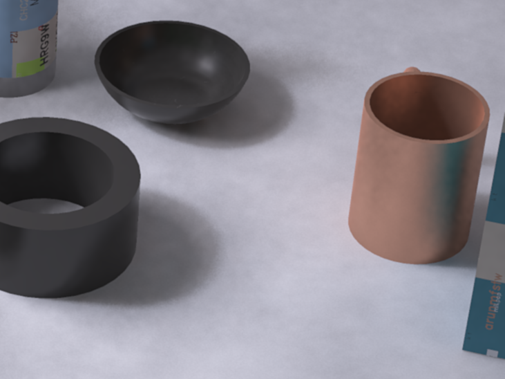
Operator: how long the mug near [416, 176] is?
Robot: approximately 0.4 feet
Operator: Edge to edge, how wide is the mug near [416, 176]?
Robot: approximately 0.2 feet
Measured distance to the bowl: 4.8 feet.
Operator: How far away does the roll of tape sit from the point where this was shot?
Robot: approximately 4.2 feet
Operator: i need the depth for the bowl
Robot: 4.8 feet
